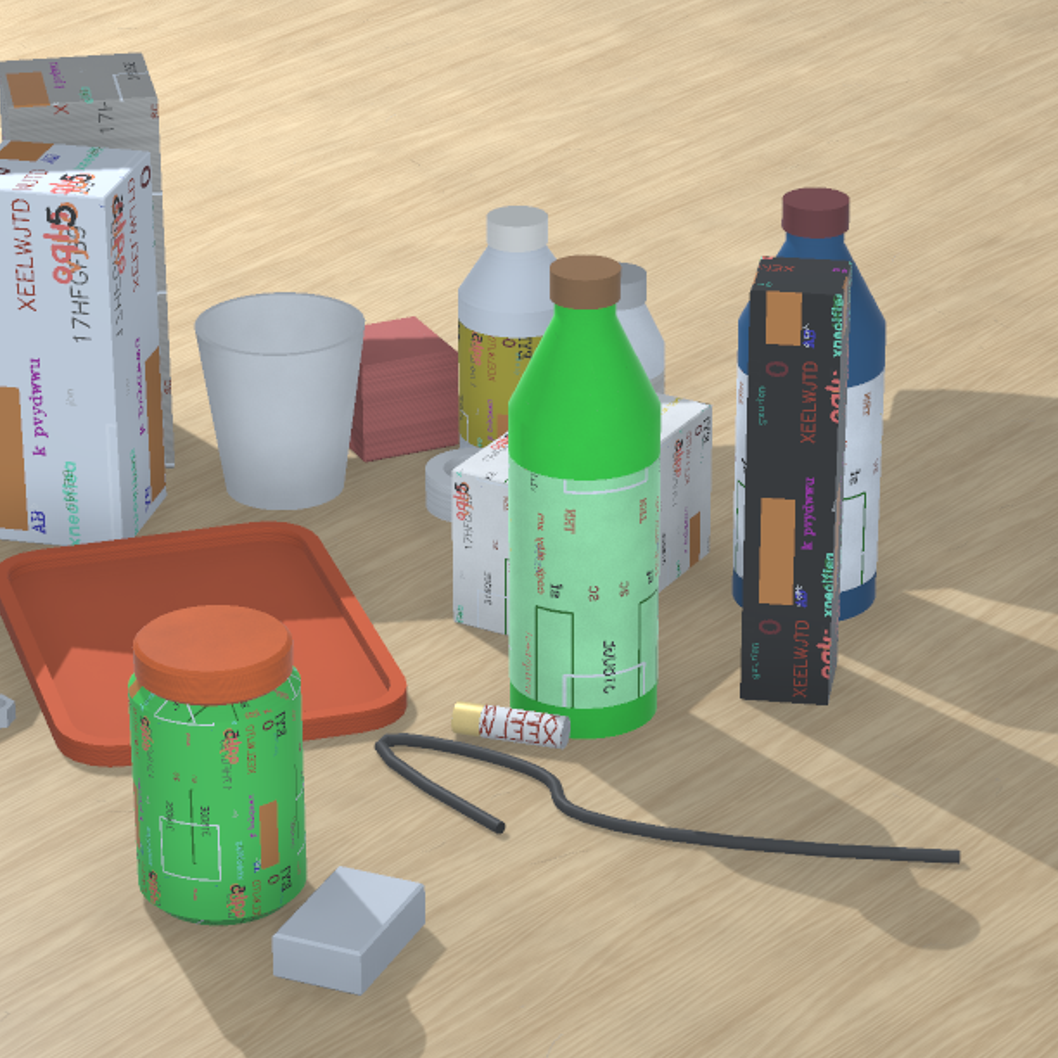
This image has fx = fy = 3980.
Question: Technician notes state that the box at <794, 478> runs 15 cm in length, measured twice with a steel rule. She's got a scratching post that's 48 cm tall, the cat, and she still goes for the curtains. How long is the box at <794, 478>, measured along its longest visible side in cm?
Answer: 15 cm

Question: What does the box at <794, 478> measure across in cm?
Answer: 3 cm

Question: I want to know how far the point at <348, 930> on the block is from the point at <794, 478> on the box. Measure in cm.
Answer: 23 cm

